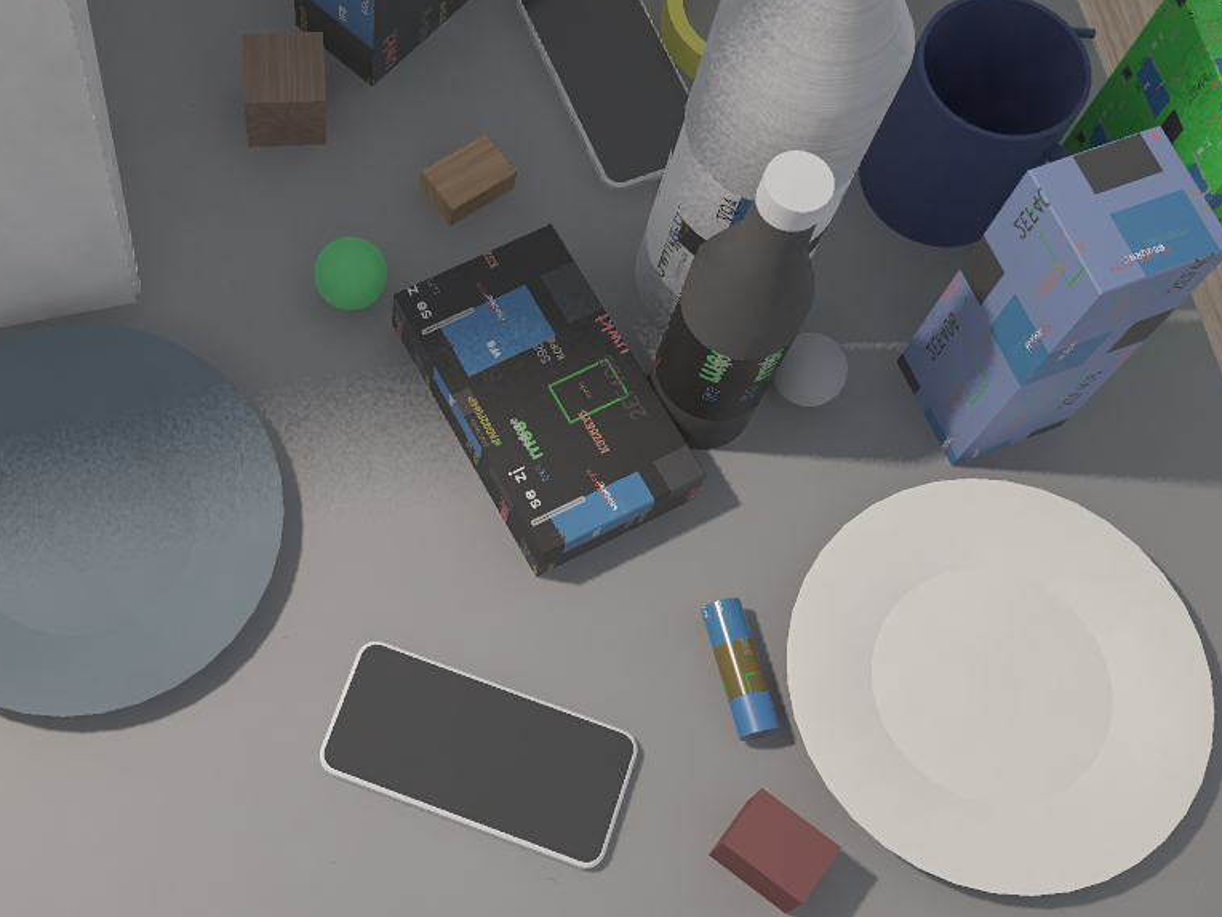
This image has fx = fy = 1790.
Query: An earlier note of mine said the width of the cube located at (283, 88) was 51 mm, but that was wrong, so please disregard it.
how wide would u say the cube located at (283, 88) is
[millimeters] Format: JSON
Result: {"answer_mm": 45}
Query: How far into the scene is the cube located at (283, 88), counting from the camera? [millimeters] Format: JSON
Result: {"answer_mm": 989}
